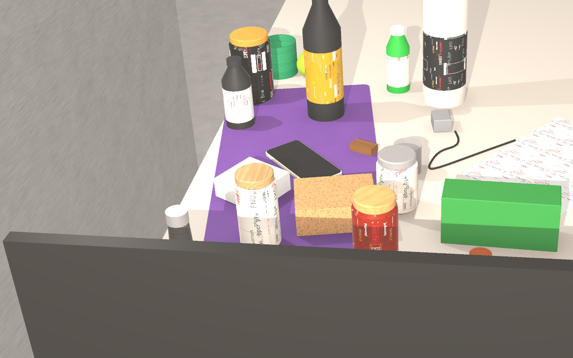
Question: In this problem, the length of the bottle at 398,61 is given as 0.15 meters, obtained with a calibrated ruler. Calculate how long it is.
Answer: 0.15 meters

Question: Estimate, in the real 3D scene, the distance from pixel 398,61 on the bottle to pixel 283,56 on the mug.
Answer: 0.27 meters

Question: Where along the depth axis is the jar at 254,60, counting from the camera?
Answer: 2 meters

